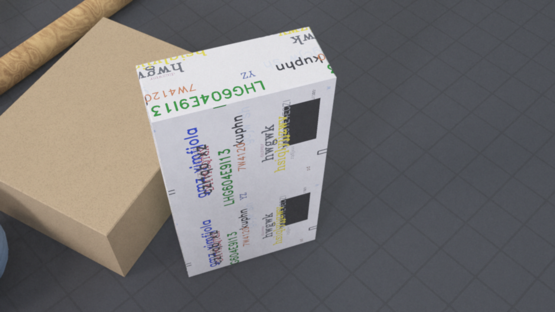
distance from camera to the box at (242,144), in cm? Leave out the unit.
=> 33.4
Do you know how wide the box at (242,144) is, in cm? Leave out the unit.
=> 9.7
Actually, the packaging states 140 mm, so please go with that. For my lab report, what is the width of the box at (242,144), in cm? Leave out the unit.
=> 14
